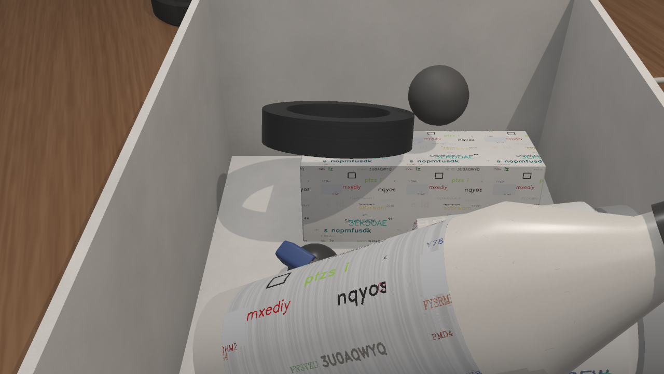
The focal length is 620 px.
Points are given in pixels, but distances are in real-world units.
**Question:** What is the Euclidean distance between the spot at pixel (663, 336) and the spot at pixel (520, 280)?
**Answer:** 10.4 centimetres

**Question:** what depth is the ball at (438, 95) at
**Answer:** 42.2 centimetres

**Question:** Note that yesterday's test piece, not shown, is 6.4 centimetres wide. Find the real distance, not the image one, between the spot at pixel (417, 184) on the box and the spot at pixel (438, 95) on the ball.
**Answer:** 7.2 centimetres

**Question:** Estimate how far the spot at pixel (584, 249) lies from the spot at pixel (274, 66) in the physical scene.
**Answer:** 39.2 centimetres

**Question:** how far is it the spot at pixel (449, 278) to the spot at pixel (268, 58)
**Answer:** 37.6 centimetres

